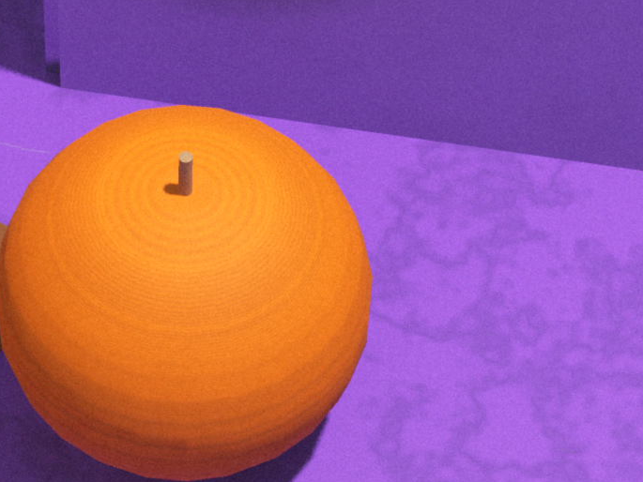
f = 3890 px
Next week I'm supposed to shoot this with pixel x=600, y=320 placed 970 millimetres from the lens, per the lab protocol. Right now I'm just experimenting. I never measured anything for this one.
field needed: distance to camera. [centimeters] 76.1
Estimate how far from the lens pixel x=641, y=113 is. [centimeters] 76.7
